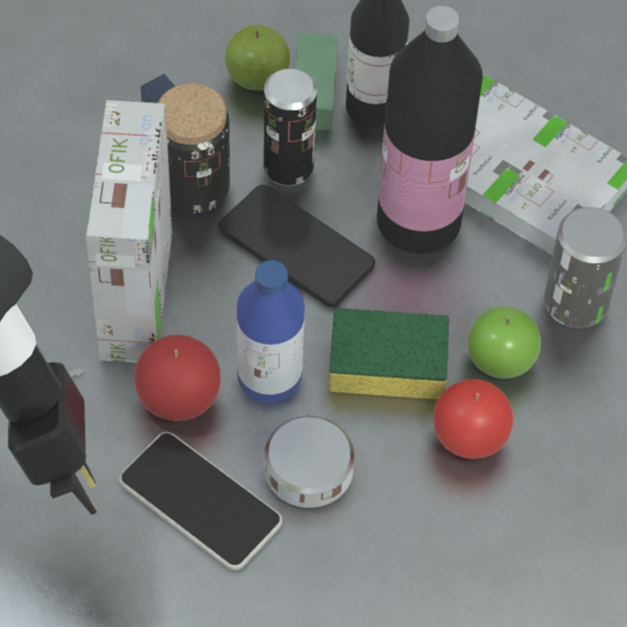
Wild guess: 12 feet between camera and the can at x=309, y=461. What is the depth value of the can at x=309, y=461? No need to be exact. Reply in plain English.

About 6 feet.

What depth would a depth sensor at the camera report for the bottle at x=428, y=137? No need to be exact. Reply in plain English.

Roughly 6 feet.

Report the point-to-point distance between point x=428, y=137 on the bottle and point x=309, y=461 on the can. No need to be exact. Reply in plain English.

It's about 1 foot.

